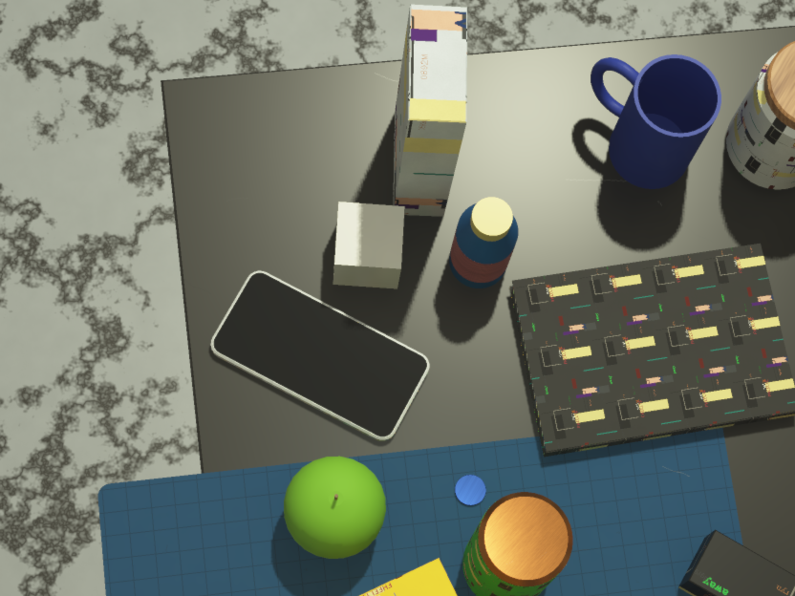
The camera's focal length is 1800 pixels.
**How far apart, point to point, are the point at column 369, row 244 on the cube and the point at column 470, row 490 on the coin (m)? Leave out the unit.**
0.2

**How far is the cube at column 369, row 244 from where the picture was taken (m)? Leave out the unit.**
1.36

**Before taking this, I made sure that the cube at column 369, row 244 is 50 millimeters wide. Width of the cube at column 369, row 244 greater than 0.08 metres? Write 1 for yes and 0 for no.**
0

